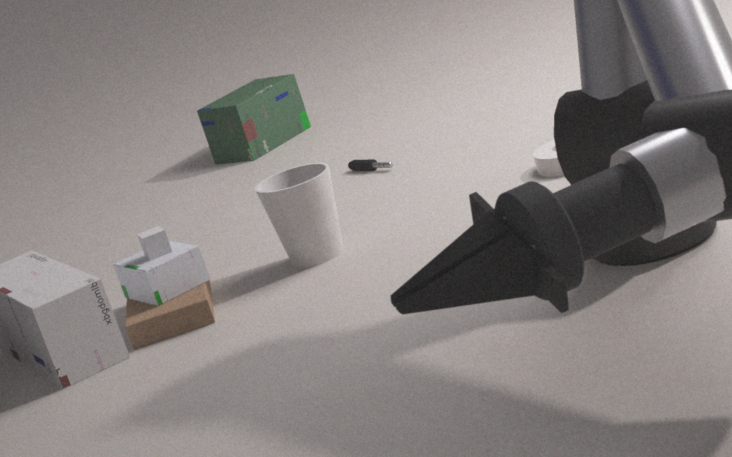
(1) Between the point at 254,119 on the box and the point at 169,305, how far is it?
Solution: 590mm
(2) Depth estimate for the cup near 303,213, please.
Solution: I'd say 1519mm.
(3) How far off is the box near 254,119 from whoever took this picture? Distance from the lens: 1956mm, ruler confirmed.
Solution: That's 1956mm.
